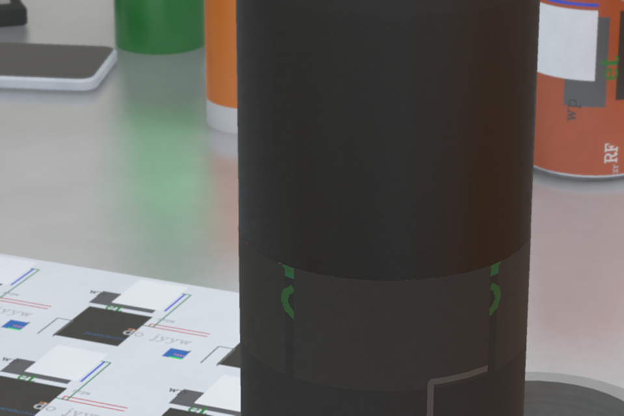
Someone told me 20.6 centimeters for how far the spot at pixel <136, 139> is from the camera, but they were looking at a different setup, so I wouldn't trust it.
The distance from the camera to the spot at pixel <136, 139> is 118.5 centimeters.
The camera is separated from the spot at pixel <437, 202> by 58.8 centimeters.
